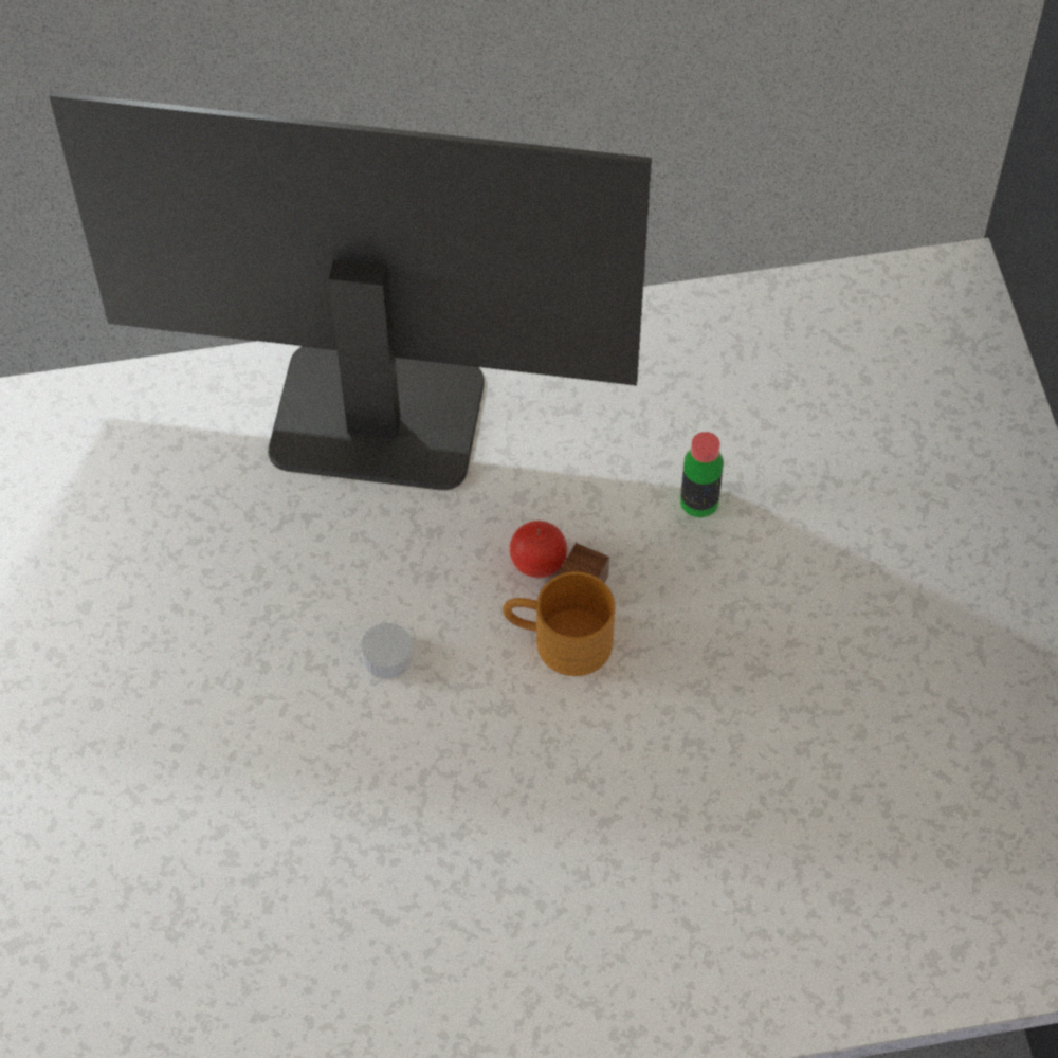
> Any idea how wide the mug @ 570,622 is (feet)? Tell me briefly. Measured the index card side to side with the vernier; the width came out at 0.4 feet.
0.3 feet wide.
